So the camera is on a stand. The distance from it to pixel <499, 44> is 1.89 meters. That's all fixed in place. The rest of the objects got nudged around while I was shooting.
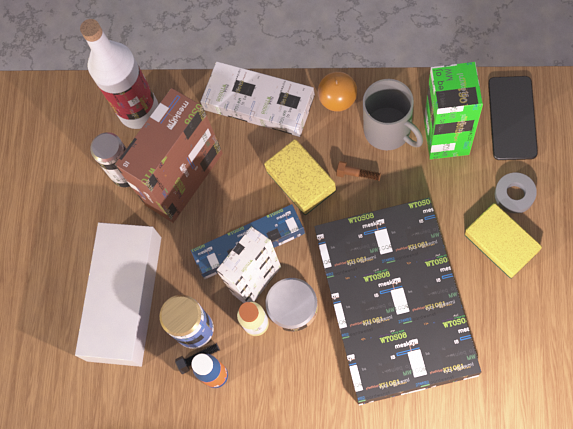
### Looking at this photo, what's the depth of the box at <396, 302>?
1.05 meters

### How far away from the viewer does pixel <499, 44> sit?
1.89 meters

